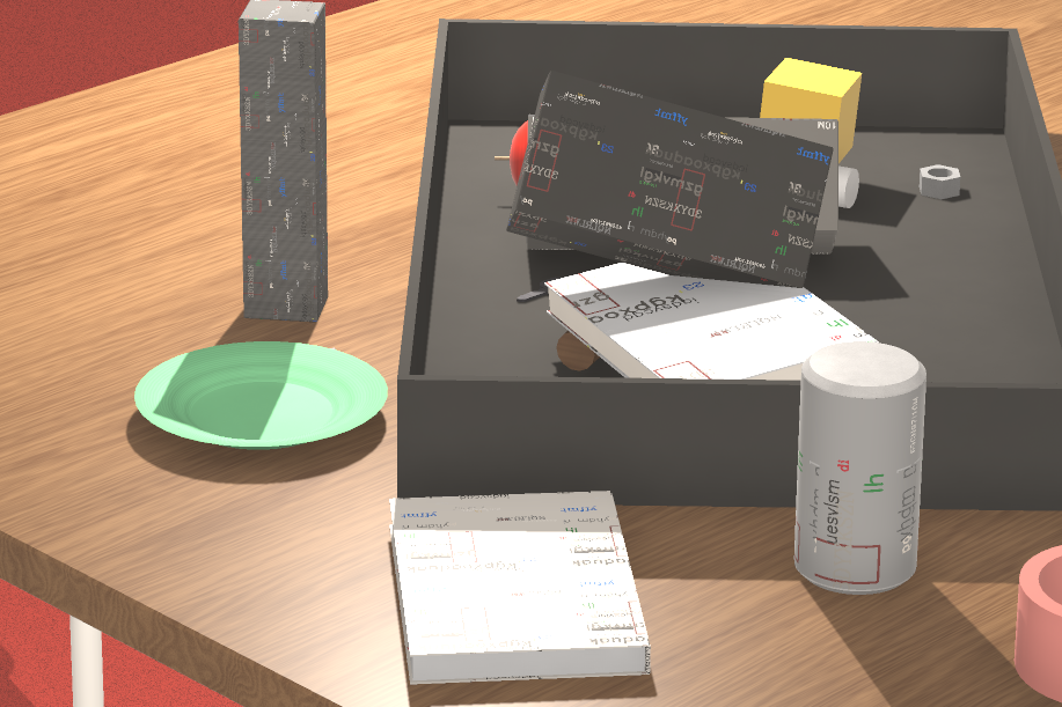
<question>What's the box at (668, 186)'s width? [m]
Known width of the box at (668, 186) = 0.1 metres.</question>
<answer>0.1 metres.</answer>
